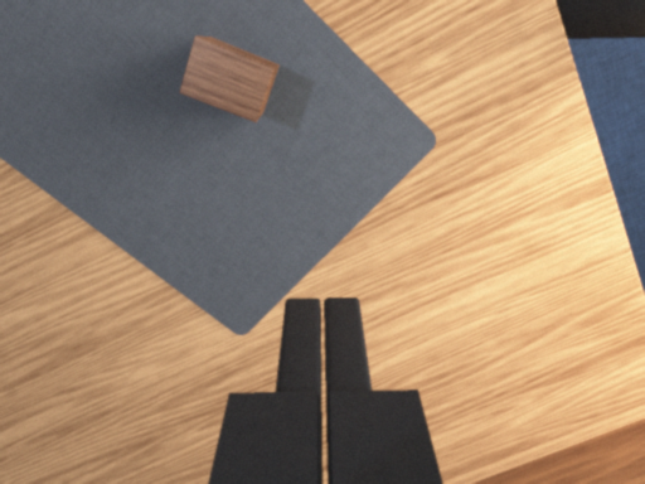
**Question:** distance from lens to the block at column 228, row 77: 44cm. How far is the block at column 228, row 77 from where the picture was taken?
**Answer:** 44cm

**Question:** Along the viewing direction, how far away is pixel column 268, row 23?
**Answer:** 49cm

